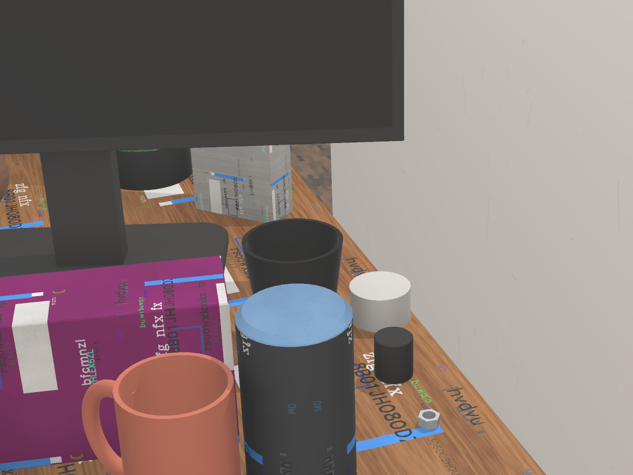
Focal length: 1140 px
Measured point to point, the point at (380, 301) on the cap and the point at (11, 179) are 0.474 m apart.
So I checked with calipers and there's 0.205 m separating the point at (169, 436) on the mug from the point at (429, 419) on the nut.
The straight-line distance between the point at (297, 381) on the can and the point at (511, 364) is 0.605 m.
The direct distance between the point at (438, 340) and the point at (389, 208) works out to 0.193 m.
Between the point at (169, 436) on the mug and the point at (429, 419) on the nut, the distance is 0.205 m.
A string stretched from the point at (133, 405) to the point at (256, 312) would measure 0.088 m.
